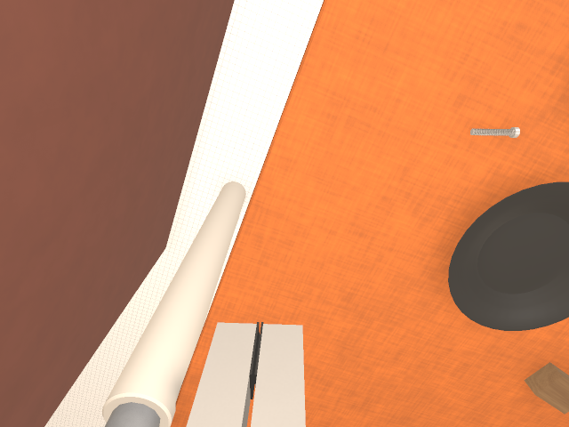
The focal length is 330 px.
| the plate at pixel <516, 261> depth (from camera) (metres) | 0.351 |
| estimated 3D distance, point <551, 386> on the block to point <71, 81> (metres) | 0.655 |
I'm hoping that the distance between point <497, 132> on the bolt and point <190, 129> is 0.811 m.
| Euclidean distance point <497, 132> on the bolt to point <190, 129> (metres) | 0.872 |
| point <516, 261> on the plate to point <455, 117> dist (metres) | 0.173 |
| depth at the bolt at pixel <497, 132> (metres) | 0.295 |
